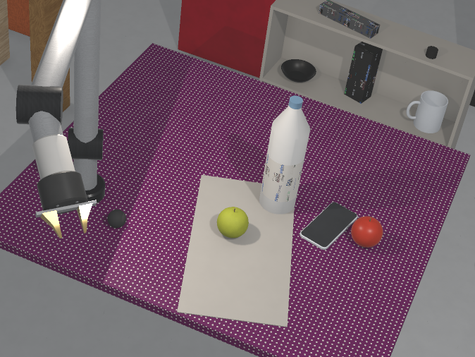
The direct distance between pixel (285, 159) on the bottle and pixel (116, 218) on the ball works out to 0.41 m.
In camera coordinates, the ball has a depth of 2.14 m.
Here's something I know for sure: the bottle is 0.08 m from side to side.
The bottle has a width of 0.08 m.
